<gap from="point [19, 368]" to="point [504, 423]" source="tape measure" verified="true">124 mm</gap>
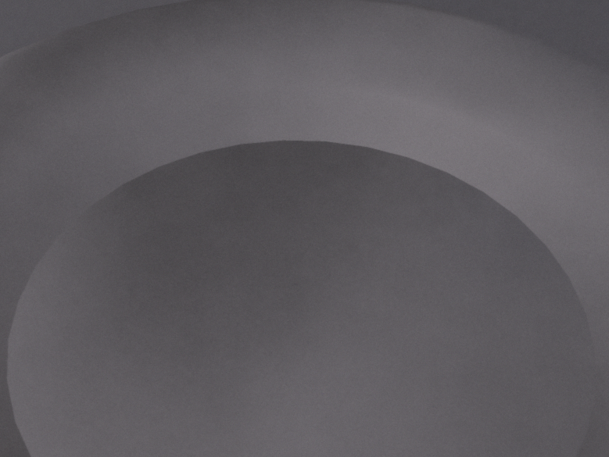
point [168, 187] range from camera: 330 mm
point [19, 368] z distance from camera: 280 mm
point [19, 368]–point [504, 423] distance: 124 mm
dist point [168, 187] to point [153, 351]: 63 mm
